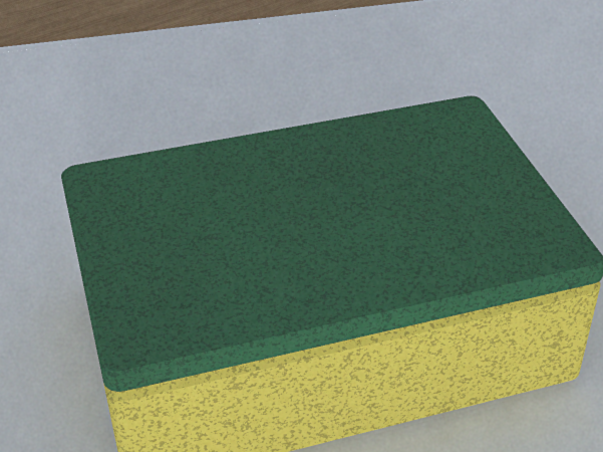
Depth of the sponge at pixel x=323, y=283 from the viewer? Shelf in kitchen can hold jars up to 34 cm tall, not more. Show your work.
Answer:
Physical span ~ 11.3 cm
Opposite edges: (92, 329), (581, 229)
Span in pixels = sqrt((581 - 92)**2 + (329 - 229)**2) = 499 px
Focal length ~ 1040 px
Distance = focal length * physical span / span in pixels = 1040 * 11.3 / 499 = 23.6 cm
